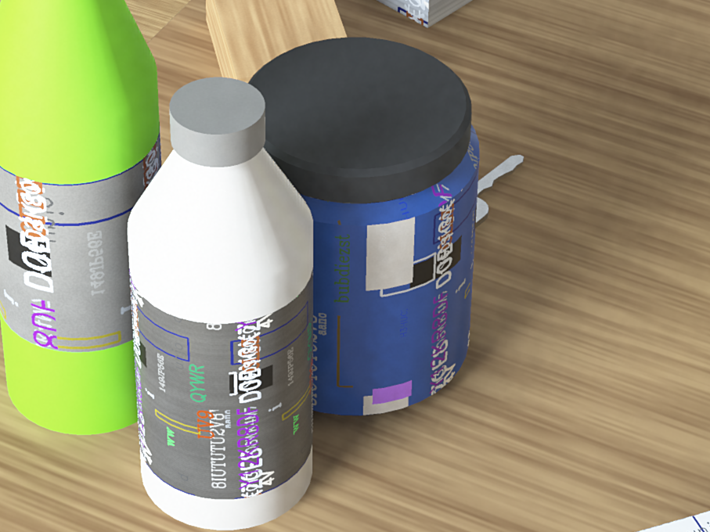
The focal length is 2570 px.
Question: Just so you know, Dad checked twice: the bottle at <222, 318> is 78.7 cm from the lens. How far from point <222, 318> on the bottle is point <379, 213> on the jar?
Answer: Approximately 7.1 cm

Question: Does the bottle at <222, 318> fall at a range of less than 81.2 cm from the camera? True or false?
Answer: True

